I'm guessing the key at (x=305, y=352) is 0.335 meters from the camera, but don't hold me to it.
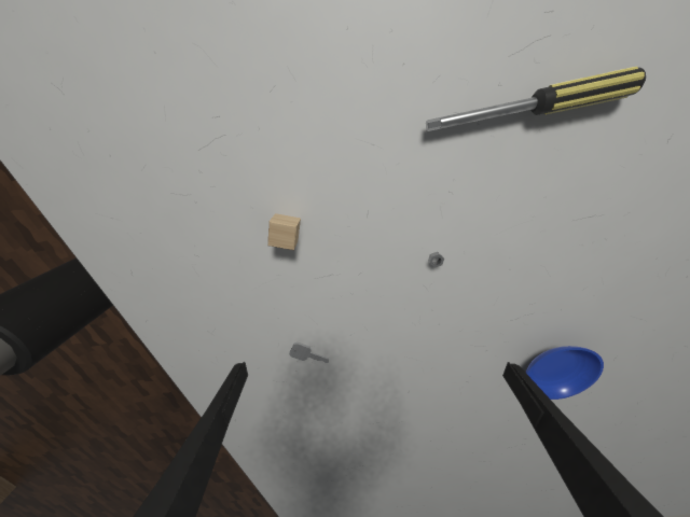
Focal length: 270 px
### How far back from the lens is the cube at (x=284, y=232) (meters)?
about 0.232 meters

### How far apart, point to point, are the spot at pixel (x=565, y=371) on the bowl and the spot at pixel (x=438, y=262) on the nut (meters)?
about 0.234 meters

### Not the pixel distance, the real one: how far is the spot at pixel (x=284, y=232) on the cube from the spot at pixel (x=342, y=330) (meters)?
about 0.141 meters

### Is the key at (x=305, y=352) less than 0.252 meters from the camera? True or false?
false

